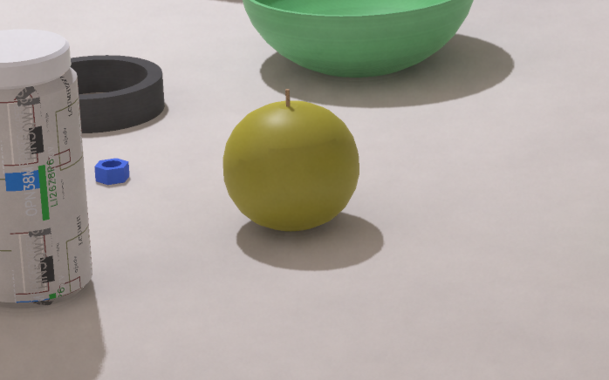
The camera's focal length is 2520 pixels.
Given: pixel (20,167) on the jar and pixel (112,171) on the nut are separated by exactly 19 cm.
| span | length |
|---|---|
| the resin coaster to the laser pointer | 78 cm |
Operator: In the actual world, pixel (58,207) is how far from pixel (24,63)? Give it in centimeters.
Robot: Around 8 cm.
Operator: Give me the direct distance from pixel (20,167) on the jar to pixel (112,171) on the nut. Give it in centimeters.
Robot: 19 cm.
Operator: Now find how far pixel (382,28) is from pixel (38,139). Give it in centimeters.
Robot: Around 35 cm.
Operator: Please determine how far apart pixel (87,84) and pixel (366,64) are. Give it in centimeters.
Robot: Around 17 cm.
